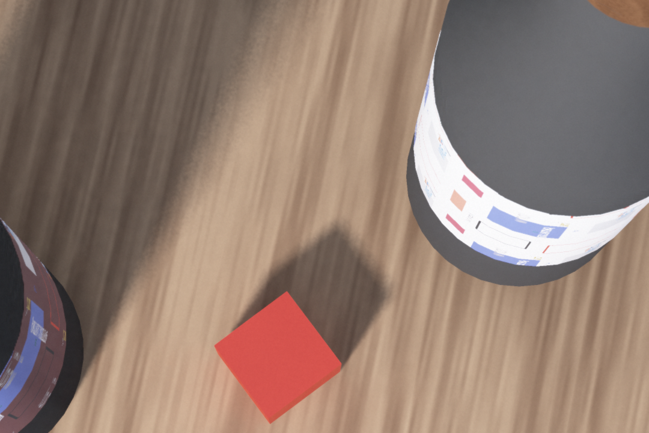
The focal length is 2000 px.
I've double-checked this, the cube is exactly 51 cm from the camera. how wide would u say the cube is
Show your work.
Distance from the camera ≈ 51.0 cm (as stated)
Opposite edges: (241, 385), (315, 329)
Span in the image = √((315 - 241)² + (385 - 329)²) = 93 px
Physical span = distance from the camera · span in the image / focal length = 51.0 · 93 / 2000 = 2.4 cm
